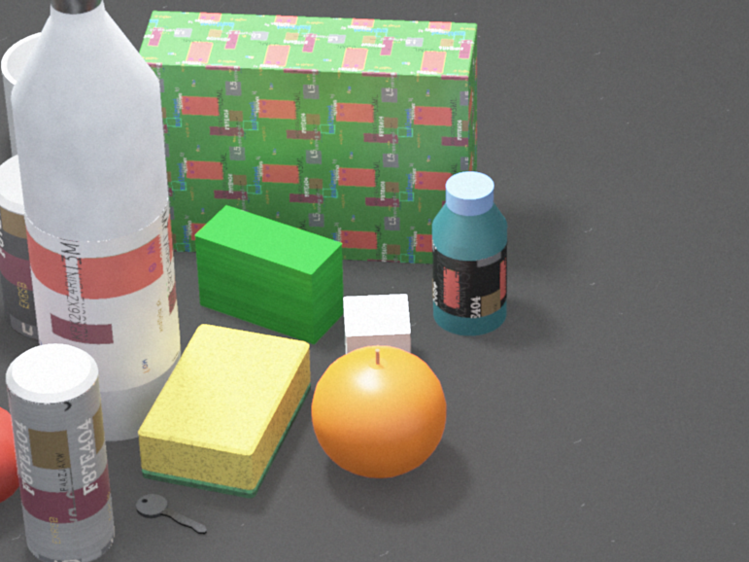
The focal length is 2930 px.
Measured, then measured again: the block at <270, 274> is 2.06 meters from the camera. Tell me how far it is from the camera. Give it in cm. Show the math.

Distance from the camera ≈ 206.0 cm (from the question)
So the depth is 206.0 cm.
